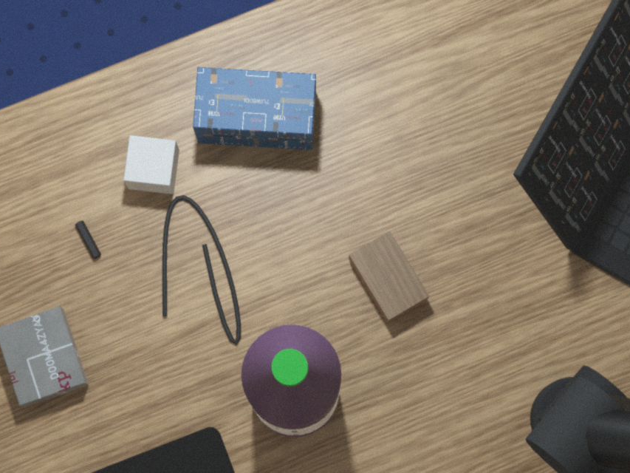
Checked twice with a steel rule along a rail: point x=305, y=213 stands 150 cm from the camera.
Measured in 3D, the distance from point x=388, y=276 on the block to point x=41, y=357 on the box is 31 cm.
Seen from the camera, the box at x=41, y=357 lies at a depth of 145 cm.
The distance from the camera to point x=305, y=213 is 150 cm.
